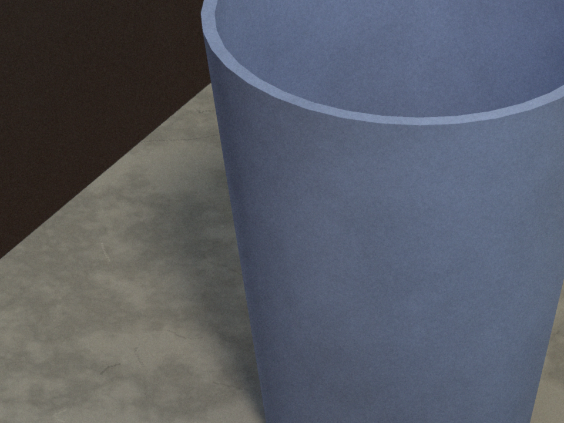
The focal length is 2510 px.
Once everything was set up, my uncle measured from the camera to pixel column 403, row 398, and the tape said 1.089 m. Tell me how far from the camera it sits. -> 1.089 m
